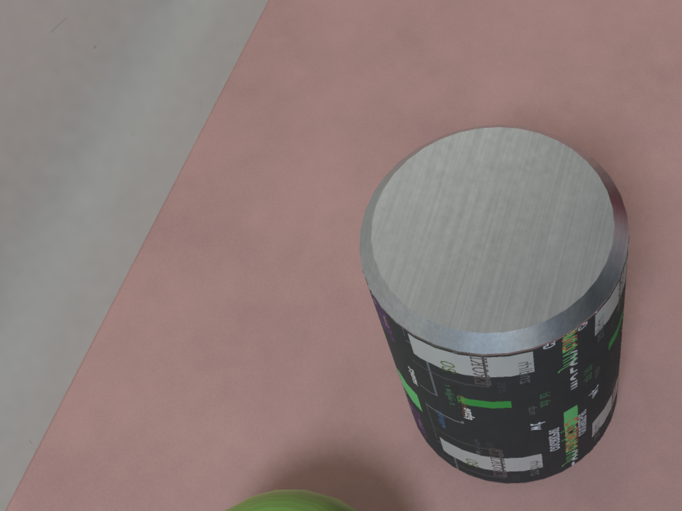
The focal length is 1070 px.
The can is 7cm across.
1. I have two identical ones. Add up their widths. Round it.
Going by the figure you gave, it's 14cm.
